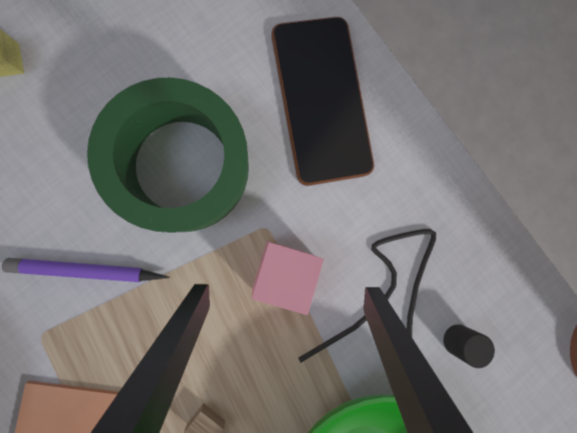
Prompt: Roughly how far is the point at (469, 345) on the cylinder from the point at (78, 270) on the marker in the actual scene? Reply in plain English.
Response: As the crow flies, the point at (469, 345) on the cylinder to the point at (78, 270) on the marker is 0.313m.

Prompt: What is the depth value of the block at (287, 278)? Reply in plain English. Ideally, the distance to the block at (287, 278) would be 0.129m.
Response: The block at (287, 278) is at a depth of 0.255m.

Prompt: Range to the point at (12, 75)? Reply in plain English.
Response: Relative to the camera, the point at (12, 75) sits at a depth of 0.282m.

